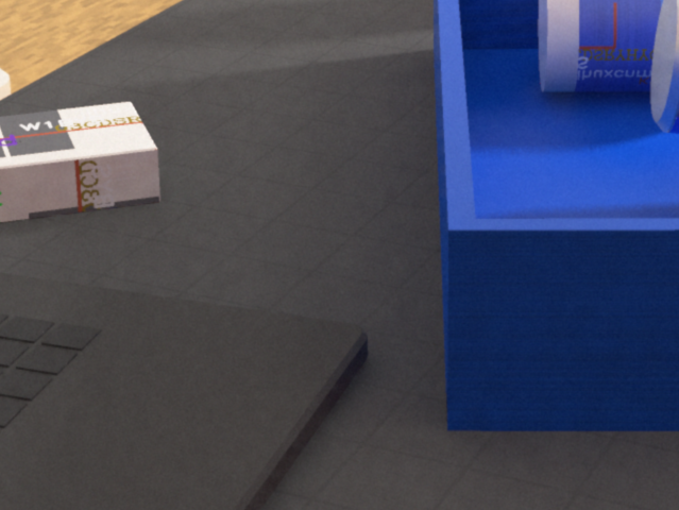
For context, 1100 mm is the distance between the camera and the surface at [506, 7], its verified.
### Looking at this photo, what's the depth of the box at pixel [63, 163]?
900 mm.

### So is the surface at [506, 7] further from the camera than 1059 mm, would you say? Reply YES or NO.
YES.

